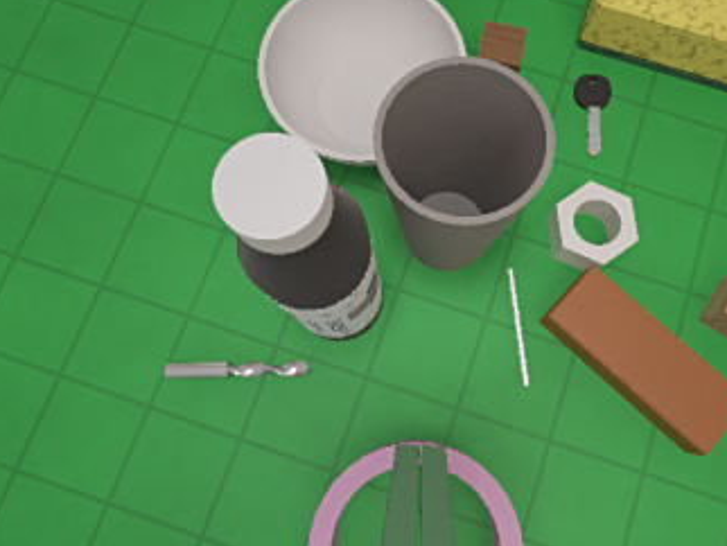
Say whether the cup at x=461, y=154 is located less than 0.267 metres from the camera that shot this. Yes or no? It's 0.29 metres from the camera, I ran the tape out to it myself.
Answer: No.
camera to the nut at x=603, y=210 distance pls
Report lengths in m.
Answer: Approx. 0.31 metres.
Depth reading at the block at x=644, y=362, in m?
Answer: Approx. 0.274 metres.
